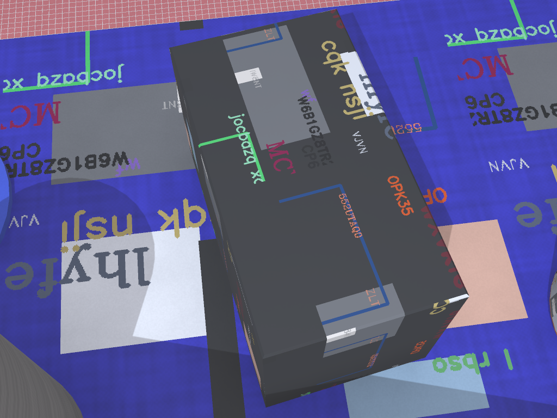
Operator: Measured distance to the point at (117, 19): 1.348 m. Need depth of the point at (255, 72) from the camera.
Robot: 0.278 m.
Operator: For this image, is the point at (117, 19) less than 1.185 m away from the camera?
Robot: No.
